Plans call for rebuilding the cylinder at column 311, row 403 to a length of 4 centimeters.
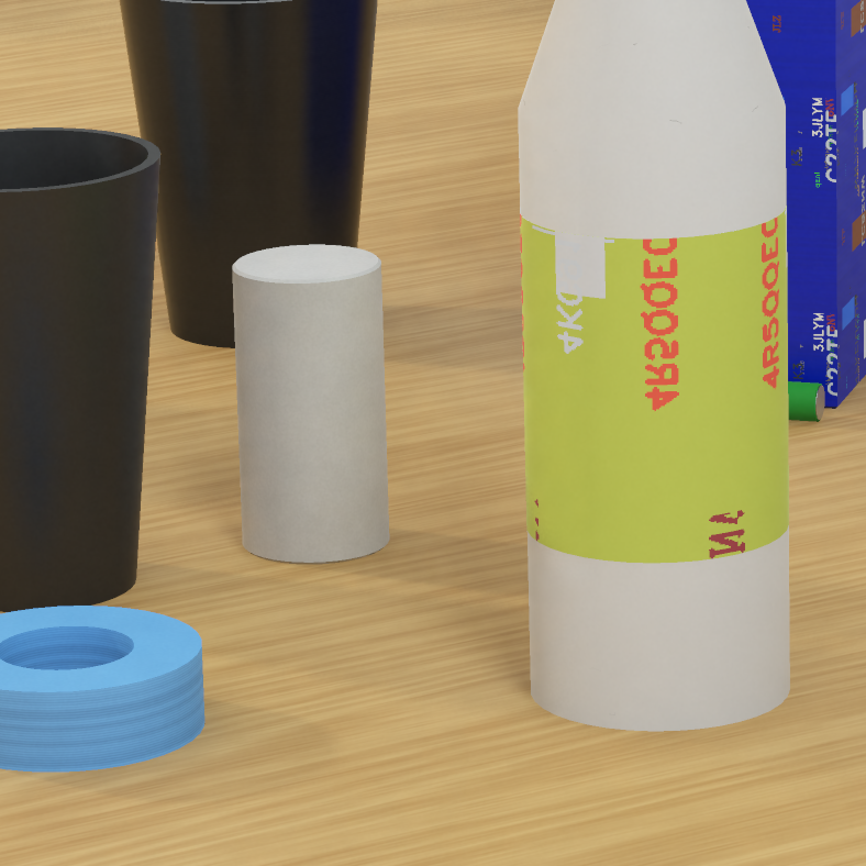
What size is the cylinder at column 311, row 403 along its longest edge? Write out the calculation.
Distance from the camera ≈ 132.0 cm
Edge pixels: (305, 245), (317, 563)
Size in pixels = √((317 - 305)² + (563 - 245)²) = 318 px
Focal length ≈ 5230 px
True size = distance from the camera × size in pixels / focal length = 132.0 × 318 / 5230 = 8.0 cm
